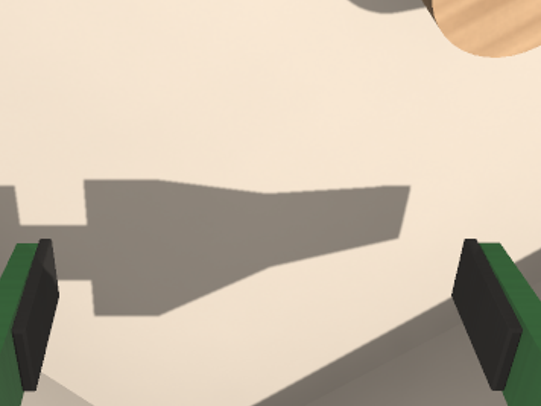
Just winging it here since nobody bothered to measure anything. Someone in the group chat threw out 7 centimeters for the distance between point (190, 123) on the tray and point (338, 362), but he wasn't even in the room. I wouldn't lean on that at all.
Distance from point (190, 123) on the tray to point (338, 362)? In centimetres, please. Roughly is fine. 8 centimeters.
